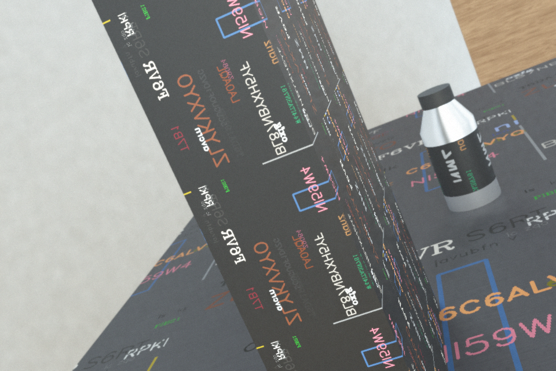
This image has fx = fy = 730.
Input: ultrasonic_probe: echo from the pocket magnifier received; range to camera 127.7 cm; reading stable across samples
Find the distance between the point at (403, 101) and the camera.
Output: 474.1 cm.
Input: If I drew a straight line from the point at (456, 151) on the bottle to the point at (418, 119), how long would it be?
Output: 45.2 cm.
